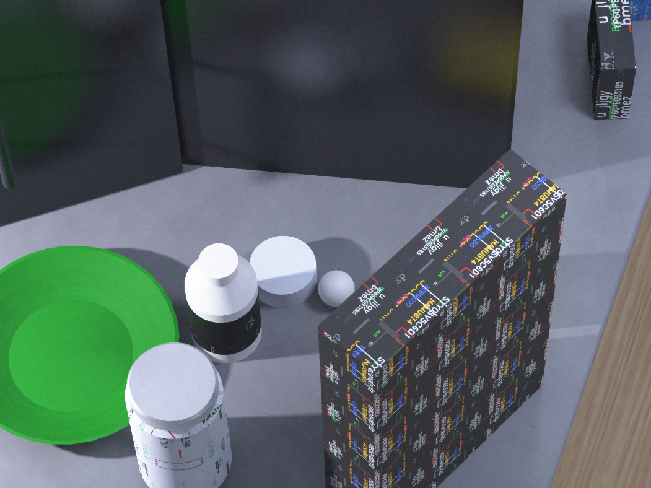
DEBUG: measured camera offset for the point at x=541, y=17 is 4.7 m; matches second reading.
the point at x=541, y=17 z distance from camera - 4.7 m
